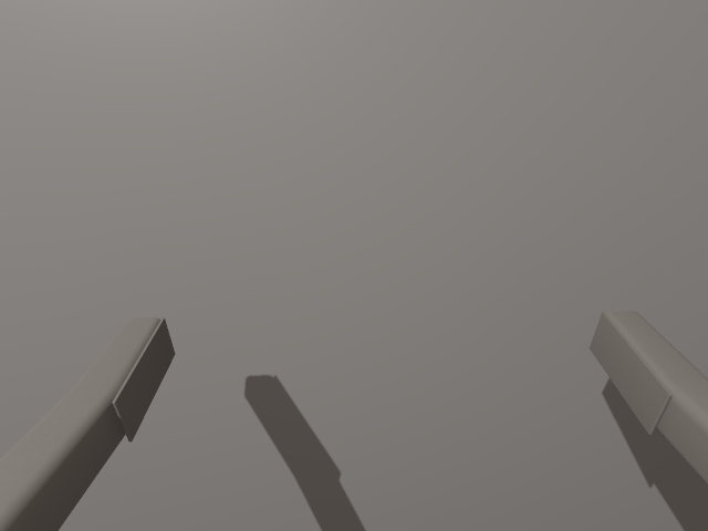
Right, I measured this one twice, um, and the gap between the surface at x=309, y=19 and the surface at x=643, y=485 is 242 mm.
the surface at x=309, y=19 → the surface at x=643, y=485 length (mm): 242
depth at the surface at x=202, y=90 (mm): 144
